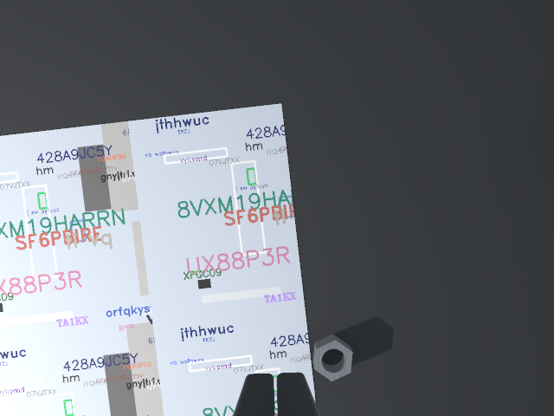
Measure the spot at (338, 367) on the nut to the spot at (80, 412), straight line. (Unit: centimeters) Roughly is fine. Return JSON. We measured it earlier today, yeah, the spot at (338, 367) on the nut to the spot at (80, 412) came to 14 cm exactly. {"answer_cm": 14}
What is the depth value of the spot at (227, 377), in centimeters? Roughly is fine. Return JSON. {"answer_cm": 23}
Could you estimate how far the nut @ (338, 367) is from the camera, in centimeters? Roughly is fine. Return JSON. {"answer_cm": 22}
